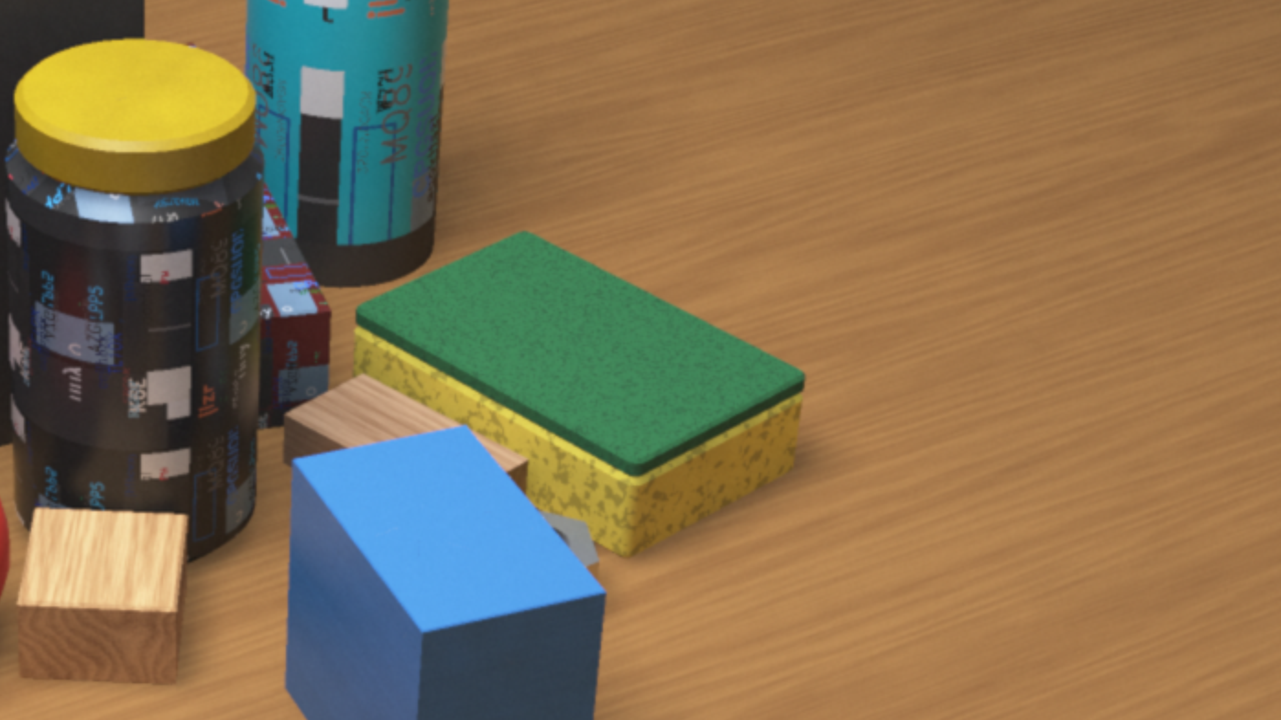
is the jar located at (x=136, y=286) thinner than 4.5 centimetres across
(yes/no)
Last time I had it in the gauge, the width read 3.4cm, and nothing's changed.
yes
